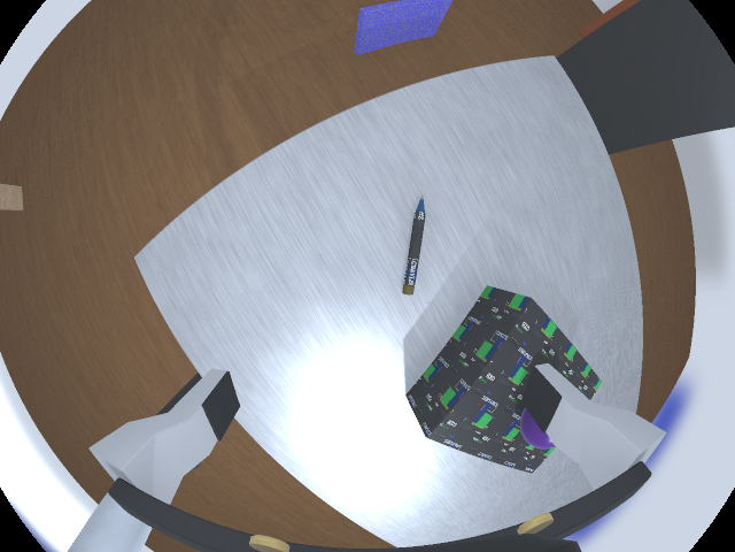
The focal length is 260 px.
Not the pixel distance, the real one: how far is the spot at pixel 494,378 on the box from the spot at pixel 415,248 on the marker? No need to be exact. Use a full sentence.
Taking depth into account, the spot at pixel 494,378 on the box and the spot at pixel 415,248 on the marker are 14 cm apart.
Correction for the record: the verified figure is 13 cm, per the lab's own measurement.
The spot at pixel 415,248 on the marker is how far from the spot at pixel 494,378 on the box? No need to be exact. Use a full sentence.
As the crow flies, the spot at pixel 494,378 on the box to the spot at pixel 415,248 on the marker is 13 cm.
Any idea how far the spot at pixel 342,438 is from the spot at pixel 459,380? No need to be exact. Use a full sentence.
Going straight from the spot at pixel 342,438 to the spot at pixel 459,380 covers 15 cm.
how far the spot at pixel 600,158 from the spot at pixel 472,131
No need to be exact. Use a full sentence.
The vector from the spot at pixel 600,158 to the spot at pixel 472,131 has a length of 24 cm.
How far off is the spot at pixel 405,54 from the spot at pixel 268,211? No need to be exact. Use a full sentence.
The segment joining the spot at pixel 268,211 and the spot at pixel 405,54 has a length of 130 cm.
